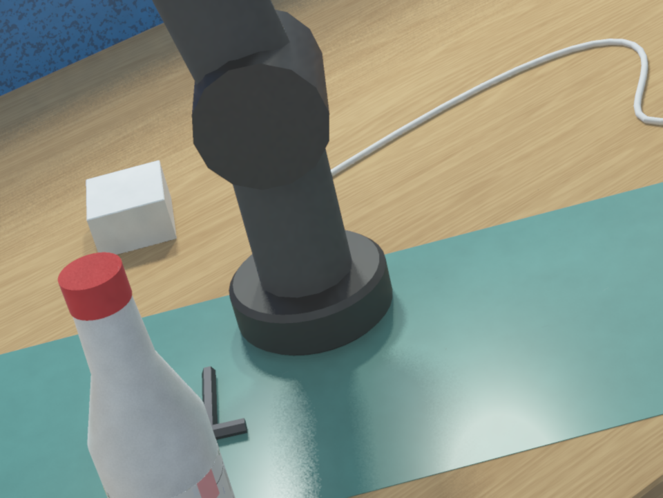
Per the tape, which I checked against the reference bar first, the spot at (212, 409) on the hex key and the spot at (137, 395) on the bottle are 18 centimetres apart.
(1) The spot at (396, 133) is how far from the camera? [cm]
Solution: 82.4 centimeters
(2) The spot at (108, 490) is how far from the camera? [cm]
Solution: 46.3 centimeters
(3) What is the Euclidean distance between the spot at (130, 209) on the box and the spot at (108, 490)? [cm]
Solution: 32 centimeters
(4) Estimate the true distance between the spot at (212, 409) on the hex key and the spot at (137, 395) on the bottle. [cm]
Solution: 18 centimeters
